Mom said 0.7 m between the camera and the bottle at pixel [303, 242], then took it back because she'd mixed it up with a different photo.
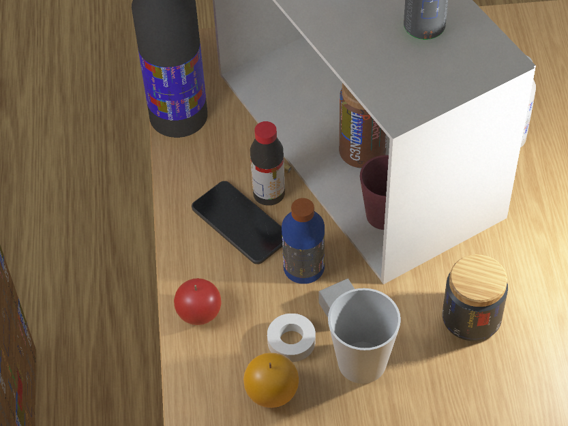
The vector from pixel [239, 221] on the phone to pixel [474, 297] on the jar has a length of 0.38 m.
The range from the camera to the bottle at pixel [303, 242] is 1.79 m.
